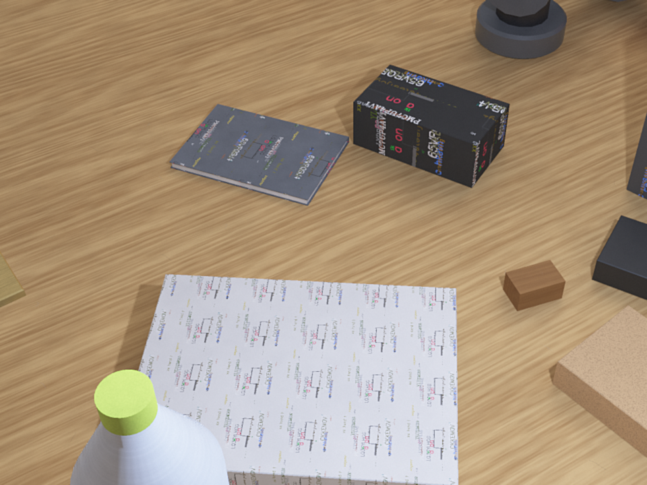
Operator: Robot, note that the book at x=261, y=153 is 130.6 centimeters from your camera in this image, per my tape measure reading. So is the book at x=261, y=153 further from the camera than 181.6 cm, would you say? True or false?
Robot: false
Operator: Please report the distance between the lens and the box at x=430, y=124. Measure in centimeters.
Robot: 123.9
